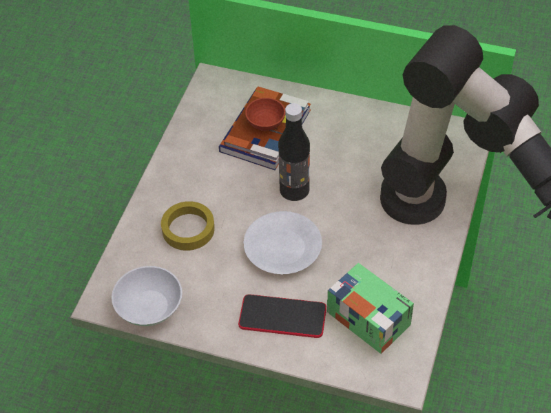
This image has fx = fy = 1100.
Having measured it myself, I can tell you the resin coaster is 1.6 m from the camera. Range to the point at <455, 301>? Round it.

~2.7 m

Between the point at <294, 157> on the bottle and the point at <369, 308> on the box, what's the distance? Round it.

~0.3 m

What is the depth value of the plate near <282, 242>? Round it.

~2.1 m

